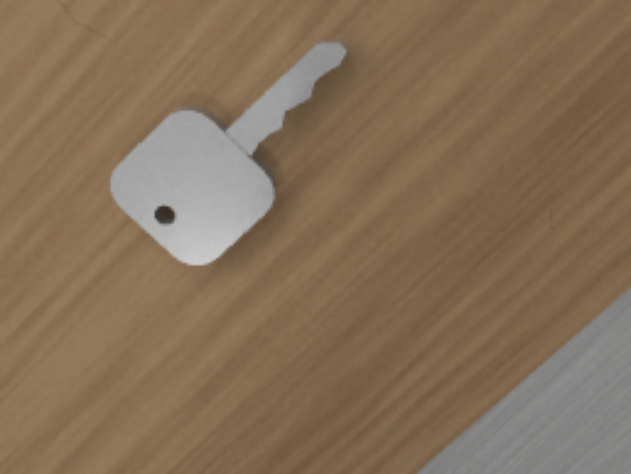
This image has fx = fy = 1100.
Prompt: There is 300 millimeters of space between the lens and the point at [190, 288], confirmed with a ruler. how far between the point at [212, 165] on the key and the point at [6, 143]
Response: 54 millimeters

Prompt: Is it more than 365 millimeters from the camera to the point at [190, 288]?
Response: Nope.

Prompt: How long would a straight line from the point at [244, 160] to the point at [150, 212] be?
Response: Straight line: 28 millimeters.

